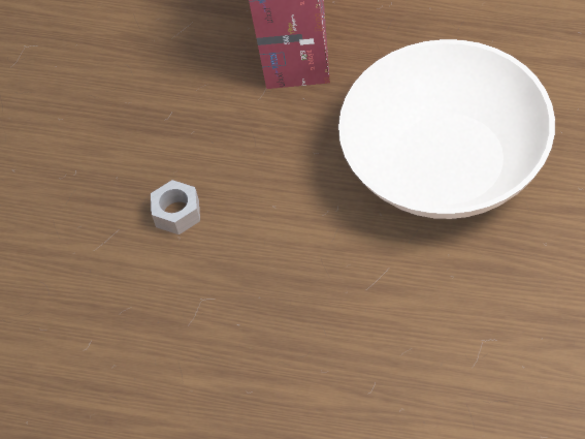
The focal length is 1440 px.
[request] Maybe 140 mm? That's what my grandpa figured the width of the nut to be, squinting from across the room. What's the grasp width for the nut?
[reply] approximately 26 mm
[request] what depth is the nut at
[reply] approximately 835 mm
